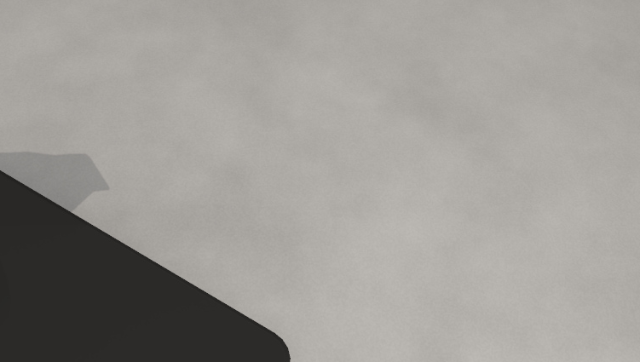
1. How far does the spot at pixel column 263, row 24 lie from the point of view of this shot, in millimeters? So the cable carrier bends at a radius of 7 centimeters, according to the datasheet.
~293 millimetres
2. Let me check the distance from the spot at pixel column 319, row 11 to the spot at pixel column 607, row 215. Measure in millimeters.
~154 millimetres
